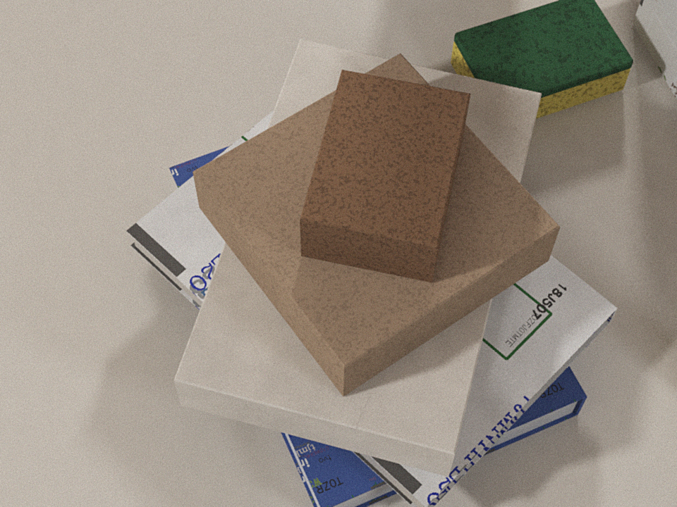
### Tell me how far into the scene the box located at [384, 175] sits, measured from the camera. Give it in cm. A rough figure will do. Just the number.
49

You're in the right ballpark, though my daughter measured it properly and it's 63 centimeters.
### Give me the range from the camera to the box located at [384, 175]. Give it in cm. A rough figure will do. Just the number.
63

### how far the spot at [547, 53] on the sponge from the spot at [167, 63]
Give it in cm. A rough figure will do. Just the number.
28

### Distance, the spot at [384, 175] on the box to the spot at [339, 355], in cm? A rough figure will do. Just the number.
10

